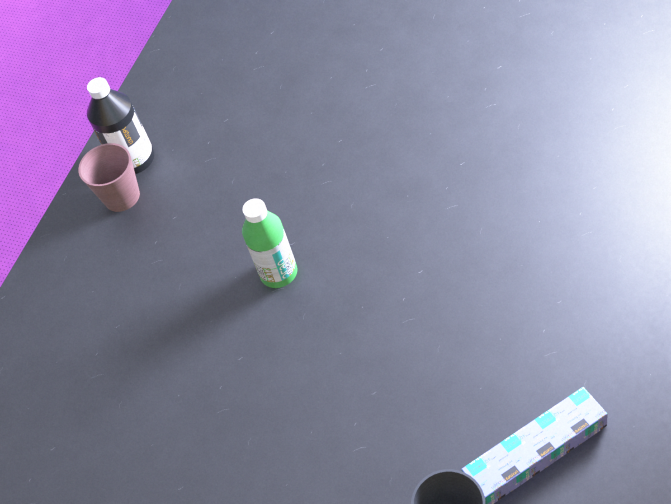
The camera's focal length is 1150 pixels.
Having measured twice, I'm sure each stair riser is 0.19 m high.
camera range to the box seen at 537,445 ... 1.38 m
